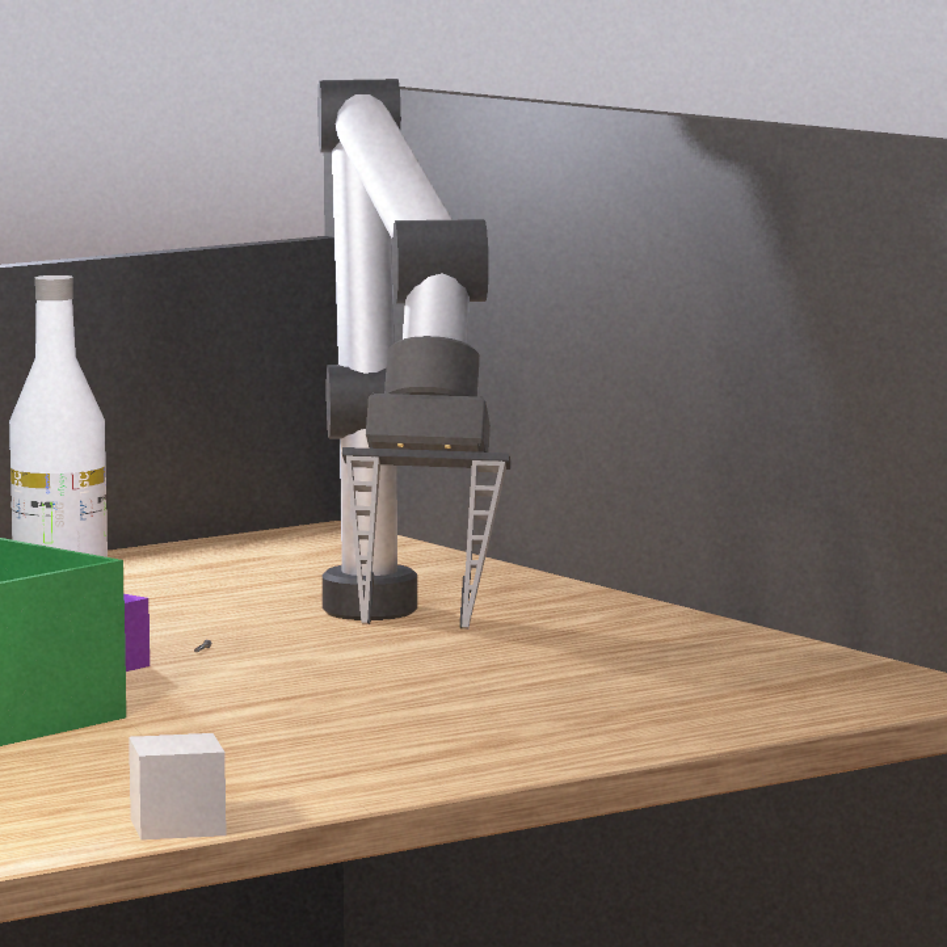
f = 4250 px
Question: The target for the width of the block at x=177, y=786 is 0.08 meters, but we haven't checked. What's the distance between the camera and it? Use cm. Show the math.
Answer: Real size ≈ 6.3 cm
Edge pixels: (129, 787), (224, 785)
Size in pixels = sqrt((224 - 129)^2 + (787 - 785)^2) = 95 px
Distance = focal length * real size / size in pixels = 4250 * 6.3 / 95 = 281.8 cm
